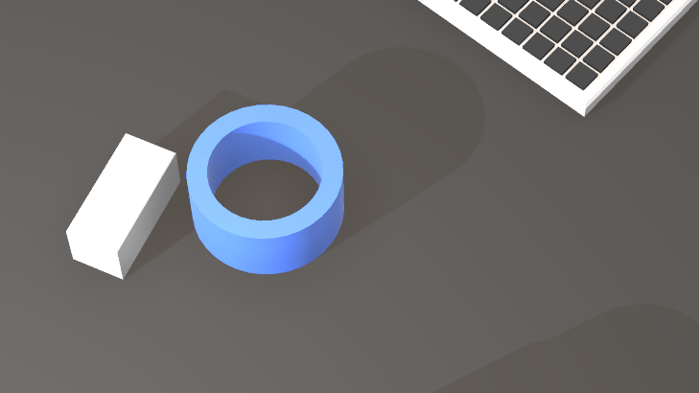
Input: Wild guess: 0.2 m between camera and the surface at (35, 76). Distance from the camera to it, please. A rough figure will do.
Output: 1.5 m
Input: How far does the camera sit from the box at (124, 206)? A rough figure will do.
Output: 1.4 m
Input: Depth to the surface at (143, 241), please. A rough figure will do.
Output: 1.4 m
